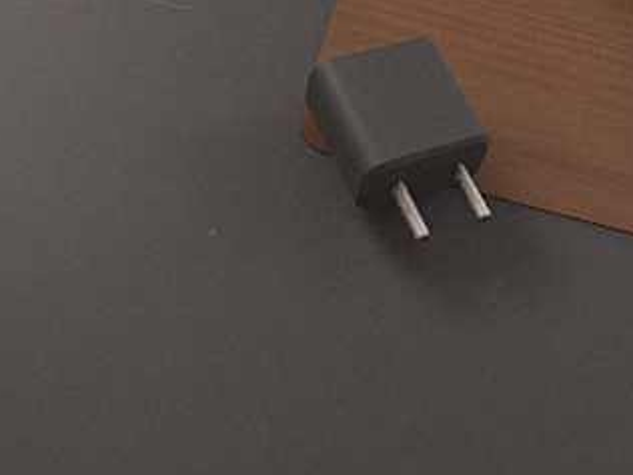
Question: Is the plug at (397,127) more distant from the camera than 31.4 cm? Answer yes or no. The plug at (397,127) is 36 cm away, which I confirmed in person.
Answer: yes

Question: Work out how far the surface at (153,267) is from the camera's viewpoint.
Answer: 35.7 cm

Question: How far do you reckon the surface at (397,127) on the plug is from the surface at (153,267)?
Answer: 10 cm

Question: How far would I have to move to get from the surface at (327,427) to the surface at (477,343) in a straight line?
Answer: 6.3 cm

